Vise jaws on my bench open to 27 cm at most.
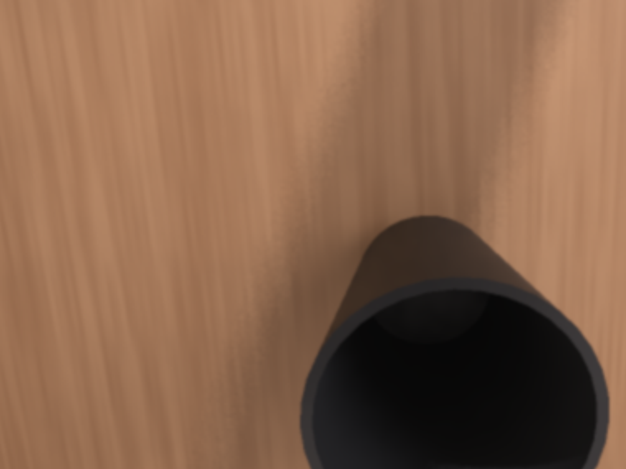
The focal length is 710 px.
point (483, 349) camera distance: 24.8 cm
